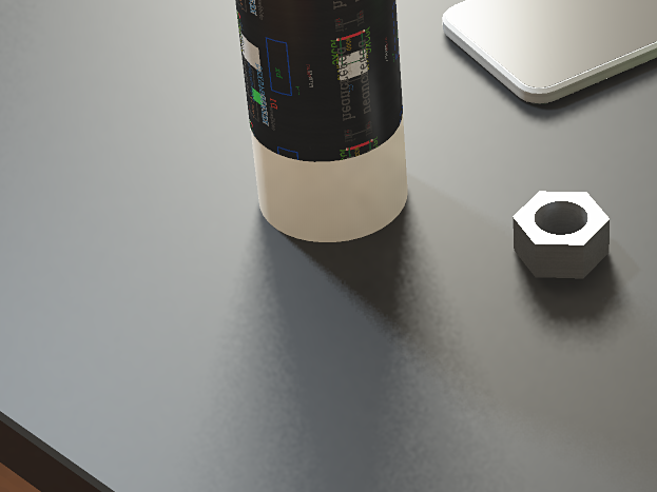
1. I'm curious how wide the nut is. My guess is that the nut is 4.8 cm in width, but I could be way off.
3.6 cm
